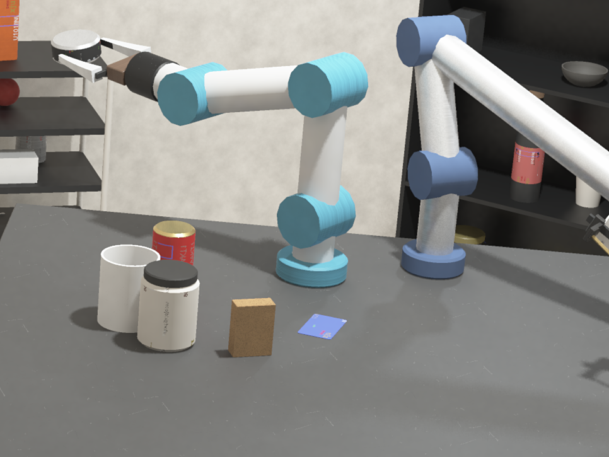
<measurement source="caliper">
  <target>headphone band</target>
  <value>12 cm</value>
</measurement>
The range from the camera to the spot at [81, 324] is 368 cm.
